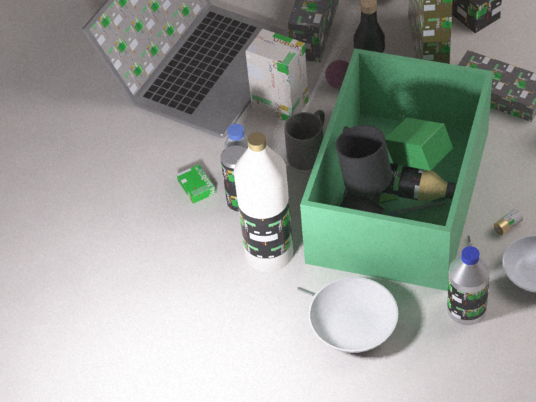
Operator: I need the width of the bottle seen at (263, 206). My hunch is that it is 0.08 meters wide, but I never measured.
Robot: 0.09 meters.
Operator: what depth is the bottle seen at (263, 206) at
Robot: 2.5 meters.
